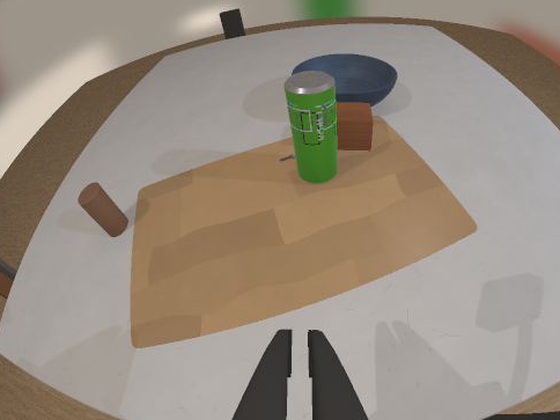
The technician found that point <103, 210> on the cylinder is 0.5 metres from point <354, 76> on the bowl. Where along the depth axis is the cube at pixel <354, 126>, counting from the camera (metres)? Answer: 0.339 metres
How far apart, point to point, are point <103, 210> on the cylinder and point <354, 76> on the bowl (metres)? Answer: 0.5 metres
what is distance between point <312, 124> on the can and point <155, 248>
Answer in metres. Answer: 0.244 metres
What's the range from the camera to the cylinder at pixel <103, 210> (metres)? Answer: 0.306 metres
